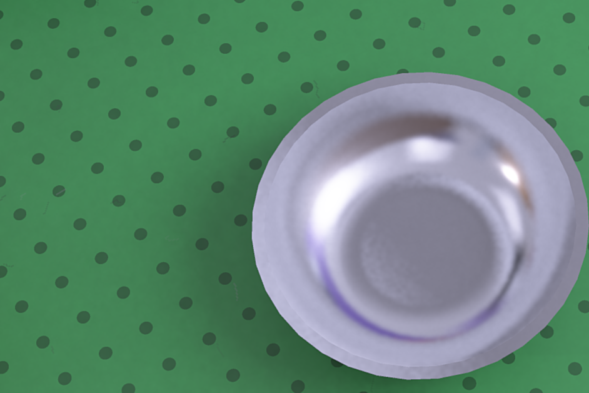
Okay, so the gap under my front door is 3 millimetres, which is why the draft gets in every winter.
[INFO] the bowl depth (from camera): 412 millimetres
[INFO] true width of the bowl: 80 millimetres
